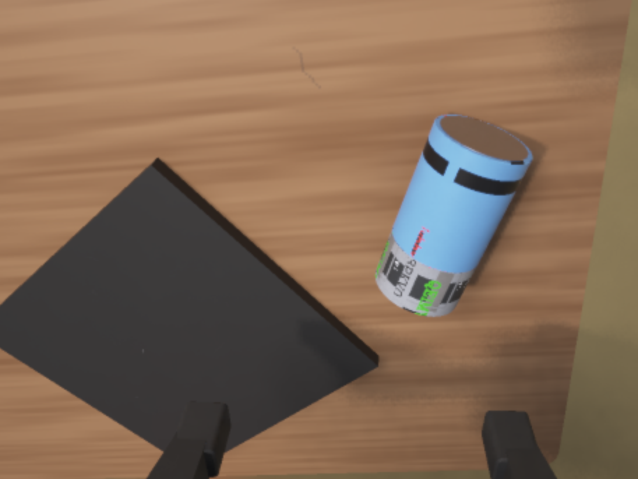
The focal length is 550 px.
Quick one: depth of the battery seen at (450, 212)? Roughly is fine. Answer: 0.13 m.
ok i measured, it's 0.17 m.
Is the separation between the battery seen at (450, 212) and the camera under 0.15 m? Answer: Nope.
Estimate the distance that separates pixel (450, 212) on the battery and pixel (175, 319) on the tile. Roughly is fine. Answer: 0.13 m.
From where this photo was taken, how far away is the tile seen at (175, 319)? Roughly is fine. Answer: 0.24 m.
